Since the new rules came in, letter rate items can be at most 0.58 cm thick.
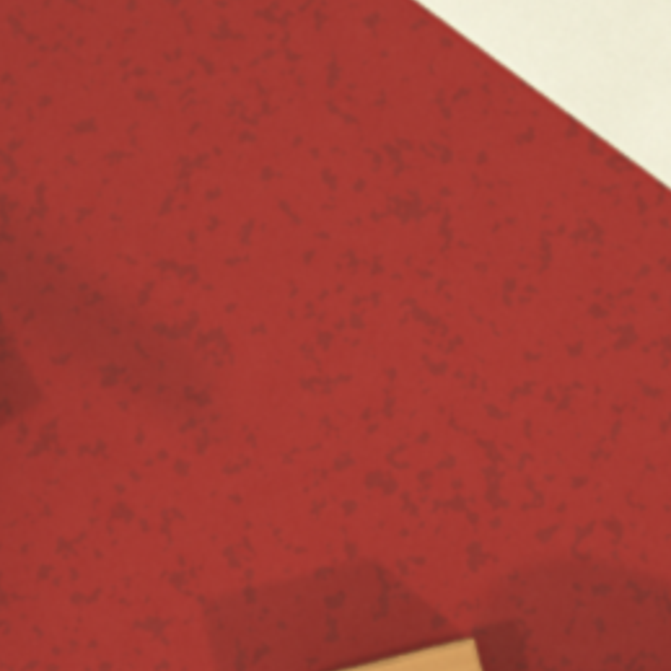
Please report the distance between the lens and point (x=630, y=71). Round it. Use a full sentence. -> The camera sees point (x=630, y=71) at a depth of 26 cm.
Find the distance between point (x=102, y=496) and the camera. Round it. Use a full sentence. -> Point (x=102, y=496) sits 24 cm from the camera.
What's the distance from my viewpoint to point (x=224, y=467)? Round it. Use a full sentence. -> The camera is separated from point (x=224, y=467) by 24 cm.
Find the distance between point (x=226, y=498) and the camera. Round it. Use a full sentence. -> The depth at point (x=226, y=498) is 24 cm.
